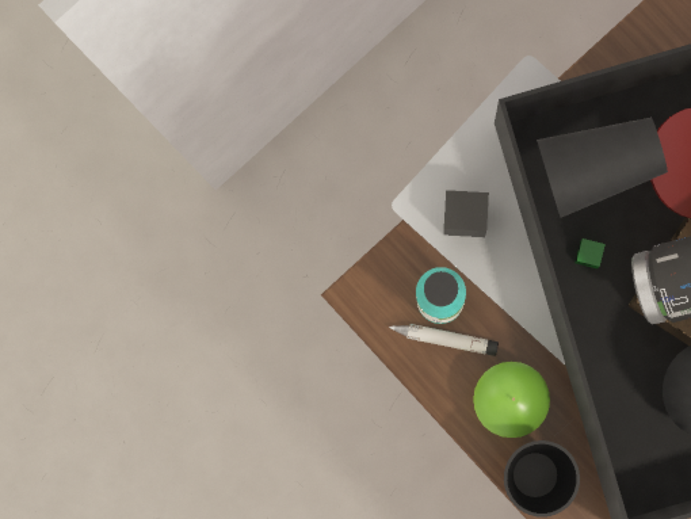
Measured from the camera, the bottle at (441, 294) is 1.44 meters away.
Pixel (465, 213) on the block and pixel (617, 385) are 0.22 meters apart.
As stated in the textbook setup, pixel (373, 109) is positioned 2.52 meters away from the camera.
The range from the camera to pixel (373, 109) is 2.52 meters.
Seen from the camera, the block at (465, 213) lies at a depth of 1.63 meters.
